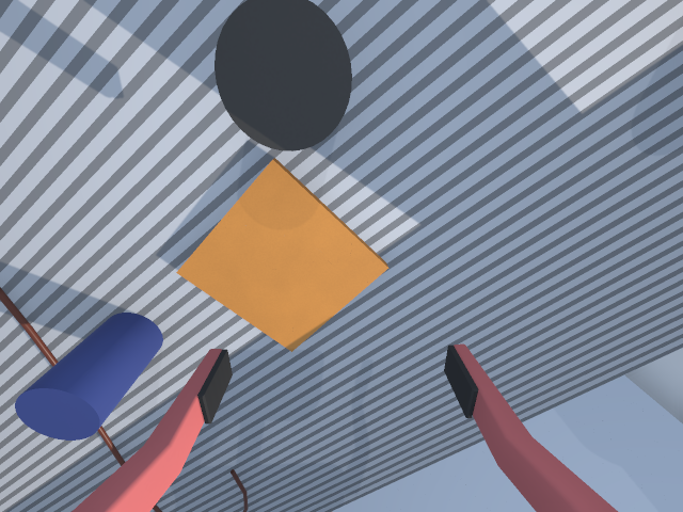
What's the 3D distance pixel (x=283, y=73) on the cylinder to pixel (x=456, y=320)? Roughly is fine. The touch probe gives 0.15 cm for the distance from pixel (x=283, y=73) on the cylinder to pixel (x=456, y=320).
0.15 cm can't be right. It looks like about 0.15 m.
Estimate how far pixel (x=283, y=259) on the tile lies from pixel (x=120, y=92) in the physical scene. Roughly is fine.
About 0.09 m
